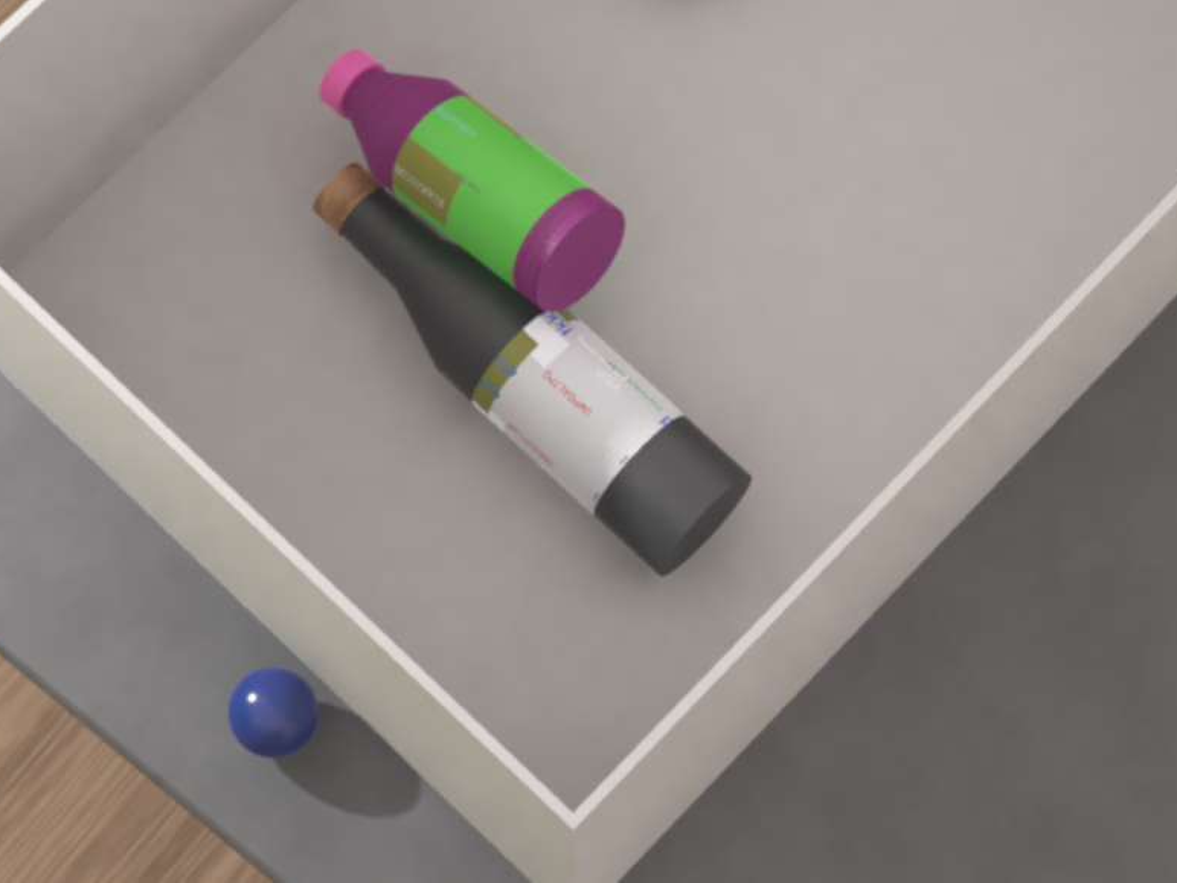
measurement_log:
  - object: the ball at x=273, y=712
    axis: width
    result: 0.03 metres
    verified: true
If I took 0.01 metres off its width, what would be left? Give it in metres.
It works out to 0.02 metres.

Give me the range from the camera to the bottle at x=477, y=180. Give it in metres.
The scene depth at the bottle at x=477, y=180 is 1.32 metres.

